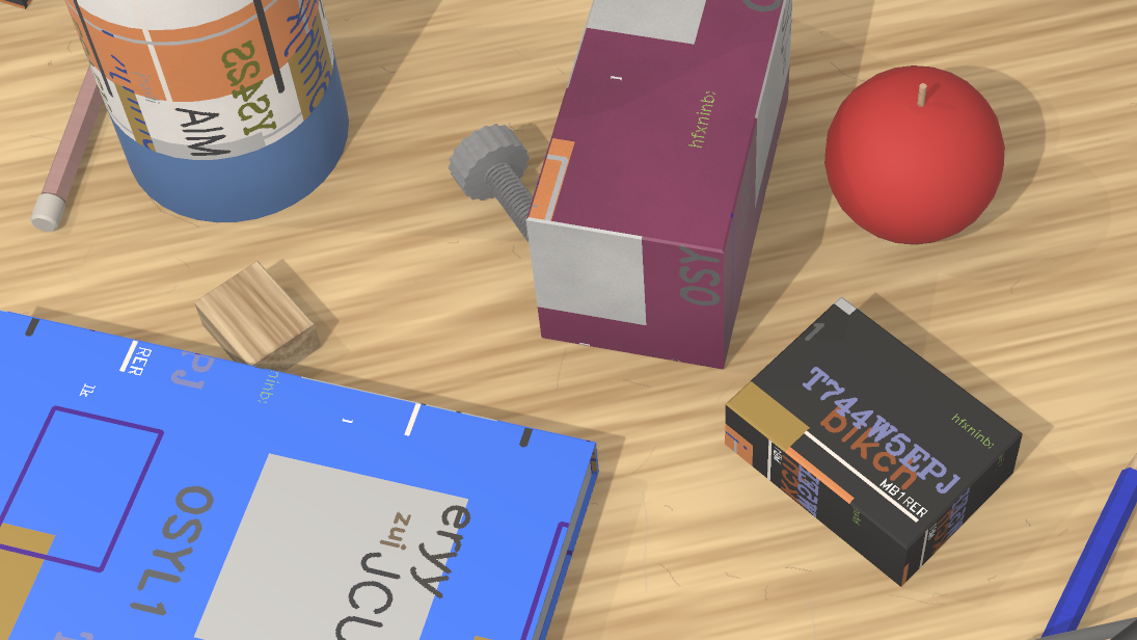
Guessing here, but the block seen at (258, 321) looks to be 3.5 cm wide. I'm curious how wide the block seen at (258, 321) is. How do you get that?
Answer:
Distance ≈ 79.3 cm
Opposite edges: (223, 283), (293, 364)
Span in pixels = √((293 - 223)² + (364 - 283)²) = 107 px
Focal length ≈ 2160 px
Actual span = distance × span in pixels / focal length = 79.3 × 107 / 2160 = 3.9 cm
